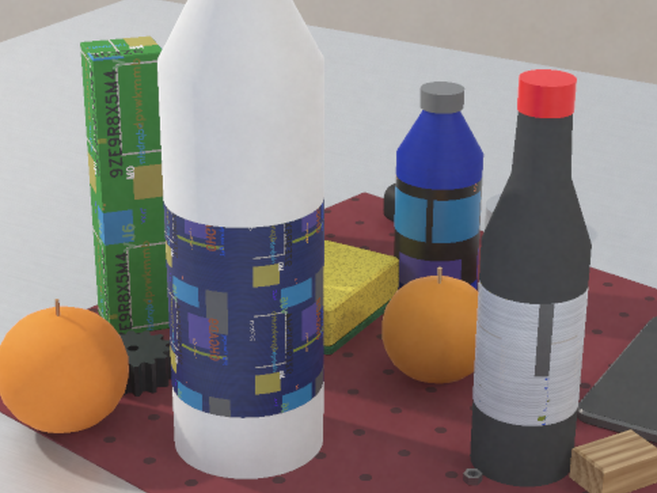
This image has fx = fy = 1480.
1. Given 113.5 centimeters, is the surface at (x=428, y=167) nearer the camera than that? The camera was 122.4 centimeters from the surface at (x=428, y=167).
no
